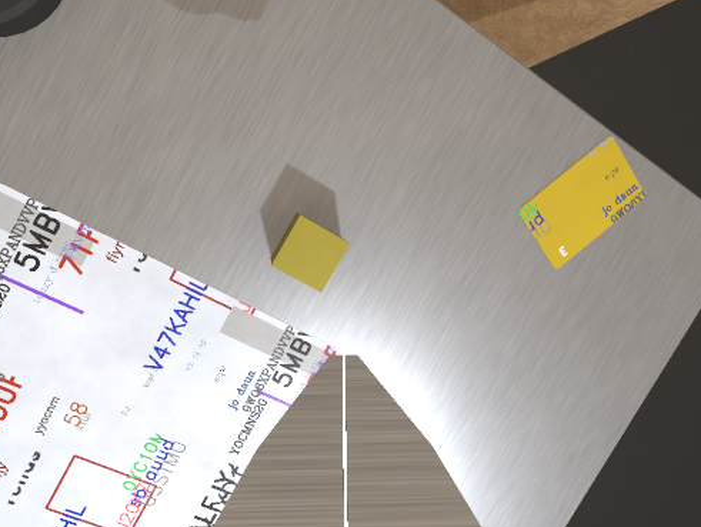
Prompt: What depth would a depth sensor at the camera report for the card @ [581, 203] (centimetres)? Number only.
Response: 32.2

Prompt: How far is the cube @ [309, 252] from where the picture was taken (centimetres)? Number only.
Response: 26.1

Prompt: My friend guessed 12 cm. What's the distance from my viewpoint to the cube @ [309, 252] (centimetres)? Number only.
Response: 26.1

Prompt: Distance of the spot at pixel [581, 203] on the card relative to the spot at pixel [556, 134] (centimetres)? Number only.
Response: 5.2

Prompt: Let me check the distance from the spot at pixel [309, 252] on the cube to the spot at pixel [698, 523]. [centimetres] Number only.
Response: 206.4

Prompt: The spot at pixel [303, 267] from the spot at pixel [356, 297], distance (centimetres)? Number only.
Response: 5.7

